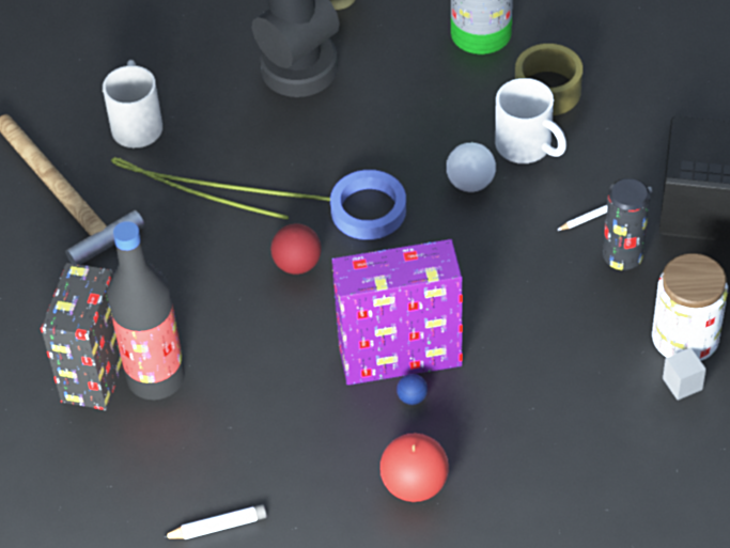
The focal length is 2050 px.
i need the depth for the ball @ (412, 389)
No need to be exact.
8ft
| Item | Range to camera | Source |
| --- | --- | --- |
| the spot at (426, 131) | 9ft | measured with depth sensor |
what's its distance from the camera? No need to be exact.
9ft
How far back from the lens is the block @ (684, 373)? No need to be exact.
8ft
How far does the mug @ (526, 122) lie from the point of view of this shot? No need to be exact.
9ft
